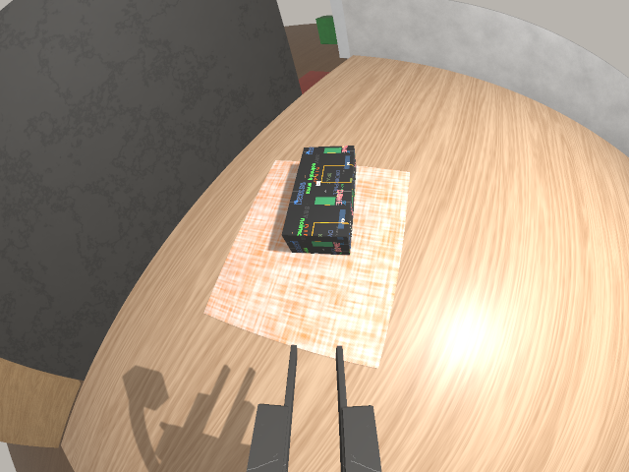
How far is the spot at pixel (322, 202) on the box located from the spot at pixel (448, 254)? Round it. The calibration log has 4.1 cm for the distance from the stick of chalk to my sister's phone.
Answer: 18 cm or so.
